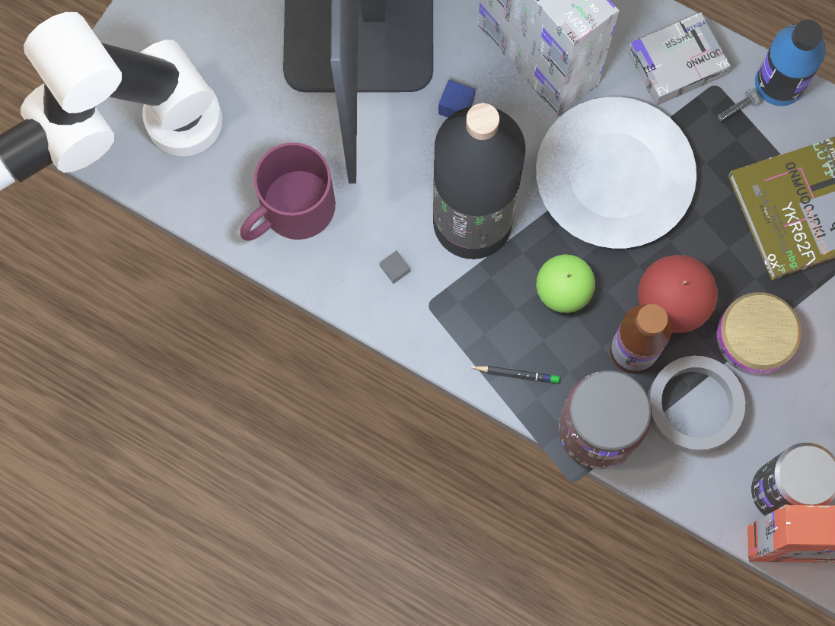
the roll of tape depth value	165 centimeters
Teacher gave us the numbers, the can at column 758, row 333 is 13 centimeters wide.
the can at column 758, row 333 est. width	13 centimeters
